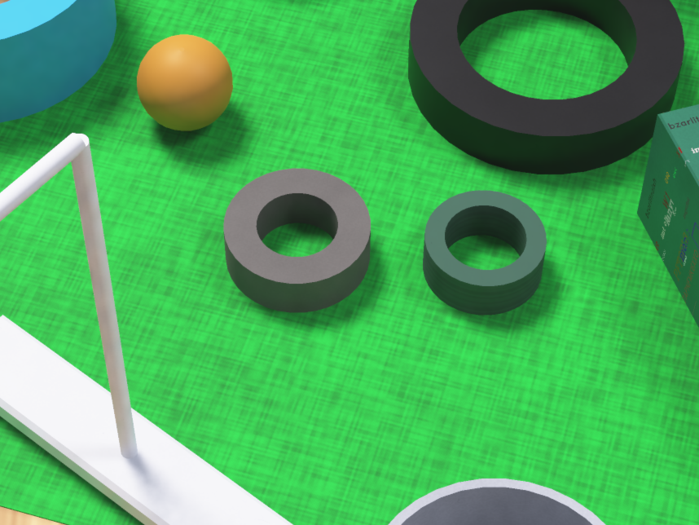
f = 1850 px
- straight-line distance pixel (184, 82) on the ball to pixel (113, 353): 169 mm.
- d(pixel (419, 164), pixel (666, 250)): 109 mm.
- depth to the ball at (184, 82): 747 mm.
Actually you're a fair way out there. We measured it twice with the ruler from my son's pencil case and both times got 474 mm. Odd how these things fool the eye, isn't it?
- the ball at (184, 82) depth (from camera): 474 mm.
